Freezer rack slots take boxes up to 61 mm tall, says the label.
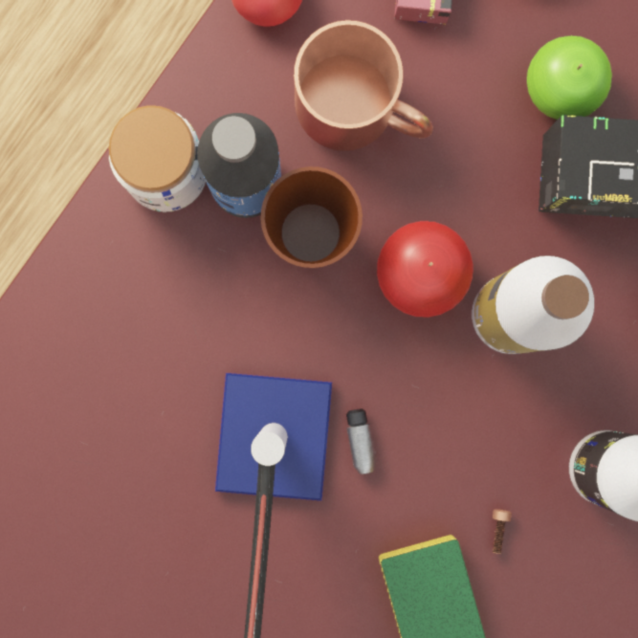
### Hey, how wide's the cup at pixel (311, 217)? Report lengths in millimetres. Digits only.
79

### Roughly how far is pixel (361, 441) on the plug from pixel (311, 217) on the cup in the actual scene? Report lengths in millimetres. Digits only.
195

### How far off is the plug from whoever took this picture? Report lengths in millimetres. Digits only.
965

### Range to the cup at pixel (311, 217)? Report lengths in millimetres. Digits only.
987

